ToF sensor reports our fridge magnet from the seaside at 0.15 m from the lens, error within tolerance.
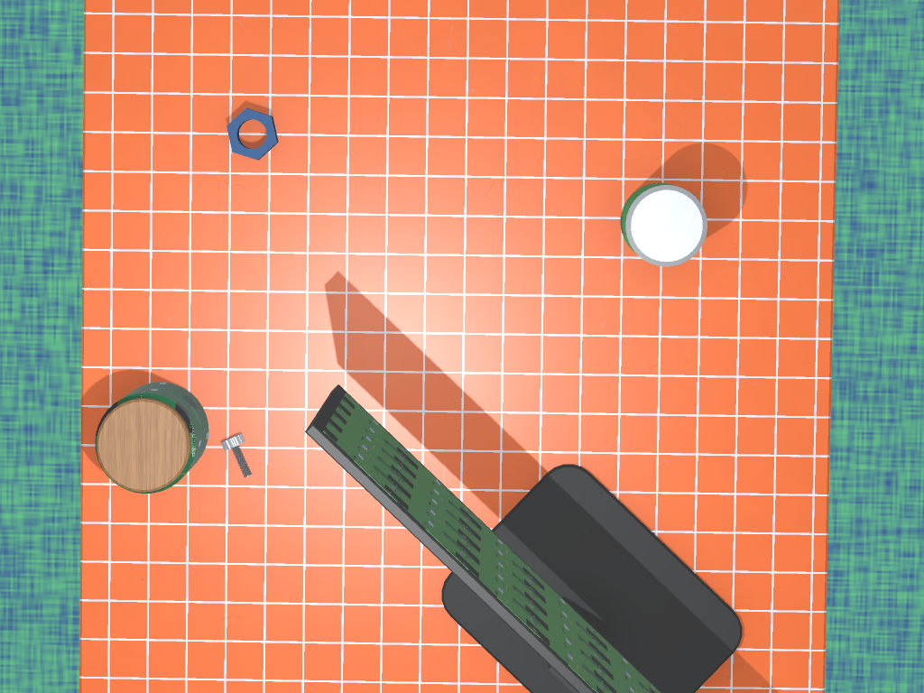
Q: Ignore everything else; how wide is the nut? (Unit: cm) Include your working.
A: Depth ≈ 273.7 cm
Opposite edges: (226, 126), (277, 142)
Size in pixels = √((277 - 226)² + (142 - 126)²) = 53 px
Focal length ≈ 3270 px
True size = depth · size in pixels / focal length = 273.7 · 53 / 3270 = 4.4 cm
